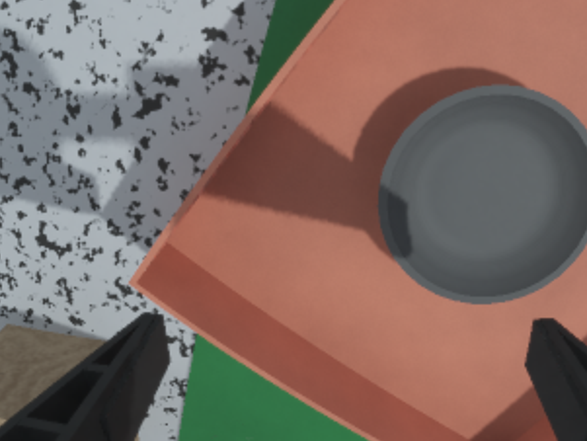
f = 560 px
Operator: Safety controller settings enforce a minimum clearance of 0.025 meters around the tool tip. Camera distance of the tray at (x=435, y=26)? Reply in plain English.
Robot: The depth is 0.169 meters.
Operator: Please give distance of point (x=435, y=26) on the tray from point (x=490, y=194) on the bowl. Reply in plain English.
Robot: Approximately 0.06 meters.
